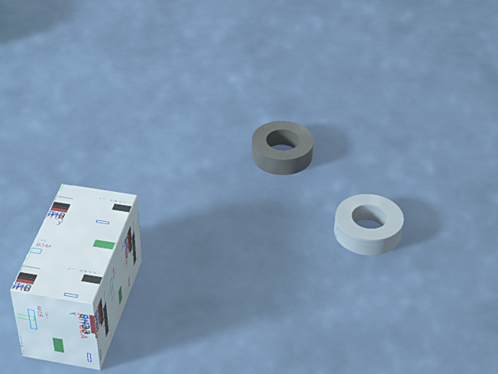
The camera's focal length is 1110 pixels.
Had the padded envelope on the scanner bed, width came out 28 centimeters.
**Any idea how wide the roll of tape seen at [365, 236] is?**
5.9 centimeters

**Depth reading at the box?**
84.7 centimeters

